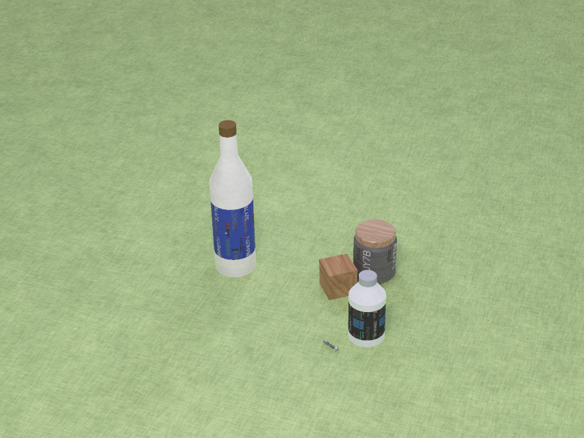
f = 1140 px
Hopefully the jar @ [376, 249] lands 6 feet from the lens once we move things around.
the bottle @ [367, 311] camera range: 6 feet.
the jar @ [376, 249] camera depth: 7 feet.
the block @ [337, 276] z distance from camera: 7 feet.
